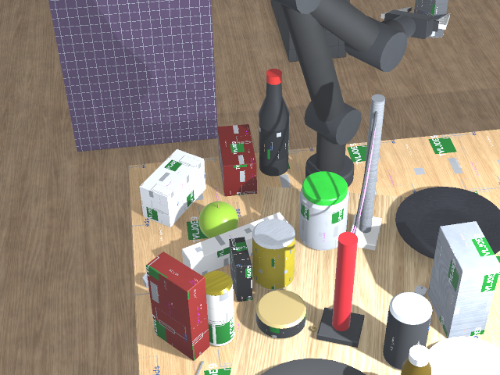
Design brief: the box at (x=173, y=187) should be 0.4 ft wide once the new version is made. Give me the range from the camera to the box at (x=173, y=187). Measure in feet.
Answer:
5.3
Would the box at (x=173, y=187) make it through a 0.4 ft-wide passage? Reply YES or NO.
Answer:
YES.
